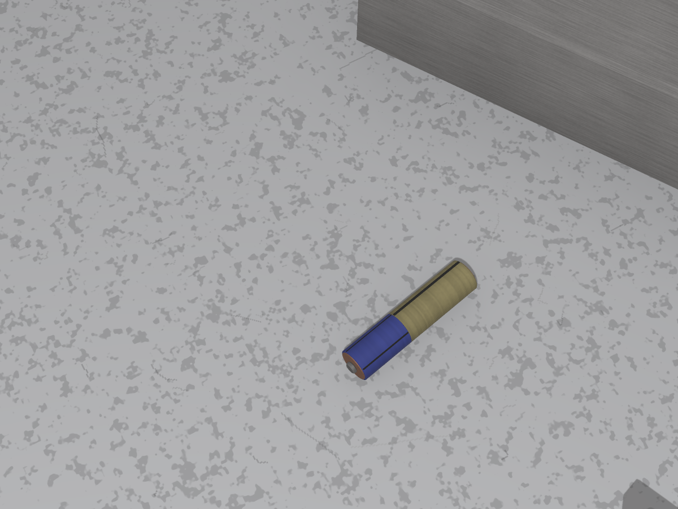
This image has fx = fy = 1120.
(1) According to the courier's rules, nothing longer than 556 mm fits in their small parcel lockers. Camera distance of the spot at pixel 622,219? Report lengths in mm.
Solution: Its depth is about 344 millimeters.
